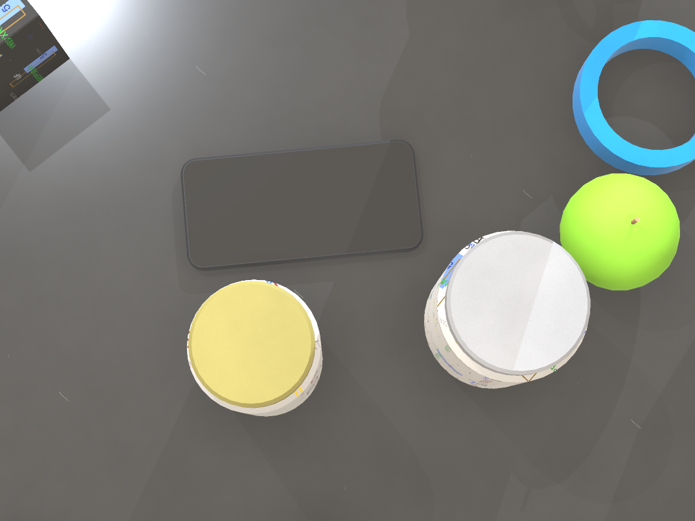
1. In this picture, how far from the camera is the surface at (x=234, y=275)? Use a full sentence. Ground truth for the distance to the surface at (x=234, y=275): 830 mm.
The camera sees the surface at (x=234, y=275) at a depth of 830 mm.
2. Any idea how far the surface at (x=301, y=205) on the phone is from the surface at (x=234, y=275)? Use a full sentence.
The Euclidean distance from the surface at (x=301, y=205) on the phone to the surface at (x=234, y=275) measures 68 mm.
